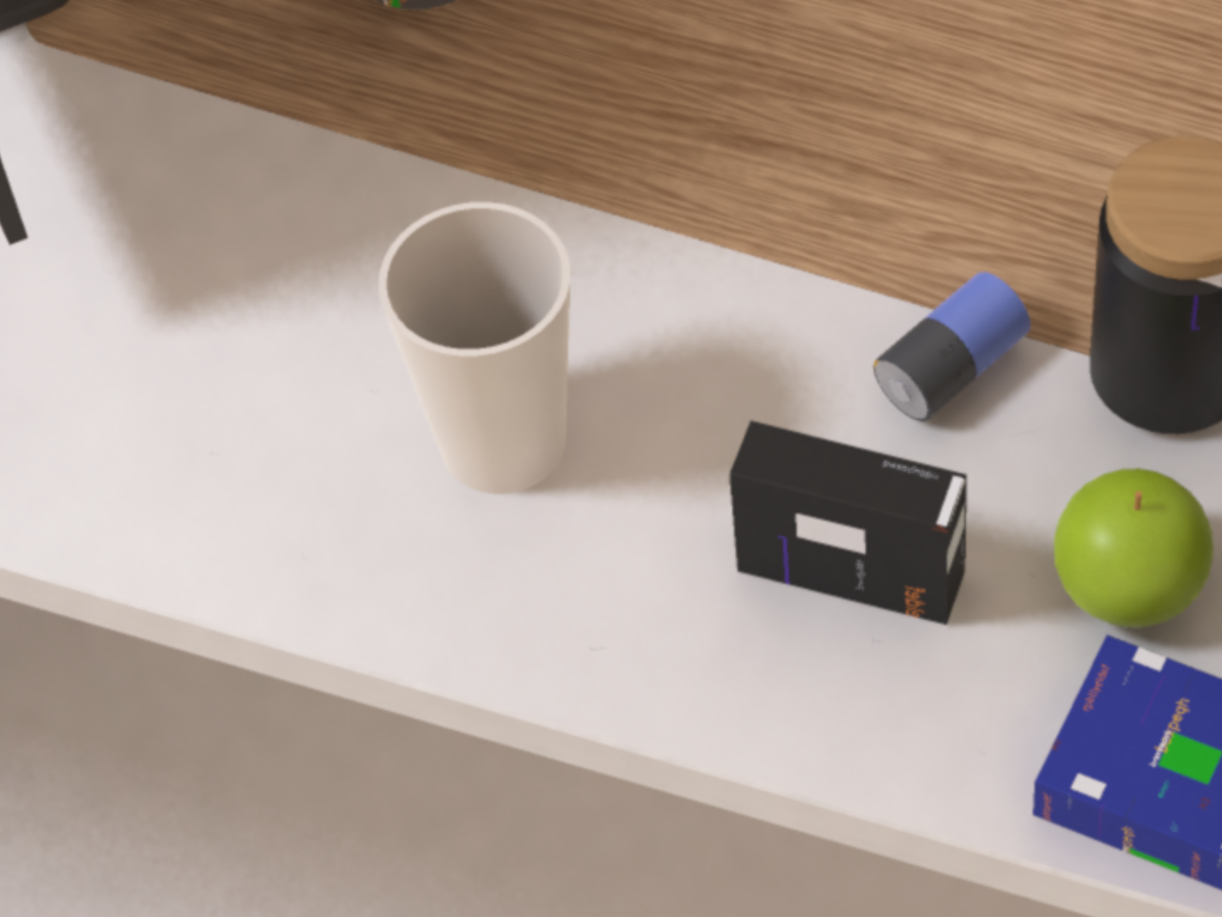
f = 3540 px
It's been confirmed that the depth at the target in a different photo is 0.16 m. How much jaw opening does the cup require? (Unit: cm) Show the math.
Depth ≈ 136.6 cm
Edges: (400, 347), (567, 347)
Apparent size = 567 - 400 = 167 px
Real size = depth × apparent size / focal length = 136.6 × 167 / 3540 = 6.4 cm
